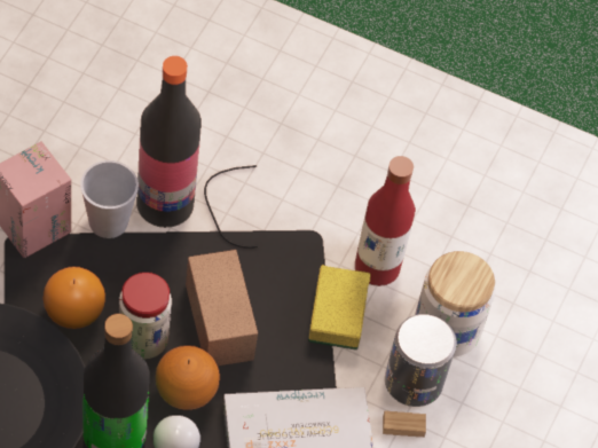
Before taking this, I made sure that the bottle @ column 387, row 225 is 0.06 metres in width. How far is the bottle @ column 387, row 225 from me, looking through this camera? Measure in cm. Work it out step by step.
Physical span ≈ 6.0 cm (given)
Opposite edges: (364, 215), (411, 226)
Apparent span = √((411 - 364)² + (226 - 215)²) = 48 px
Focal length ≈ 2130 px
Depth = focal length · physical span / apparent span = 2130 · 6.0 / 48 = 266.2 cm
